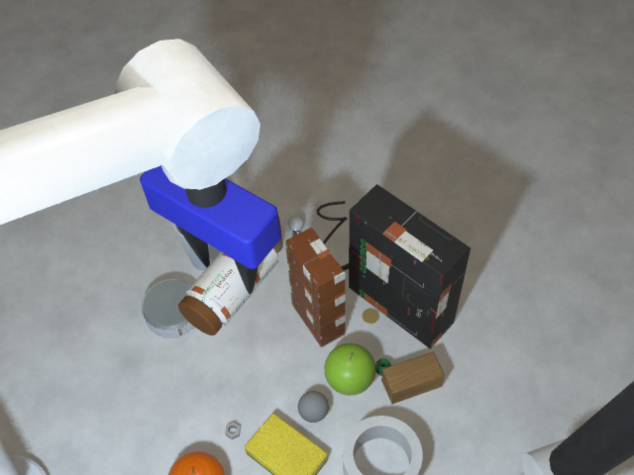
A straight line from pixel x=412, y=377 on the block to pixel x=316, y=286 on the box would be 197 mm long.
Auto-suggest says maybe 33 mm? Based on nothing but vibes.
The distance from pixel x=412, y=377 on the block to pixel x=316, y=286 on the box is 197 mm.
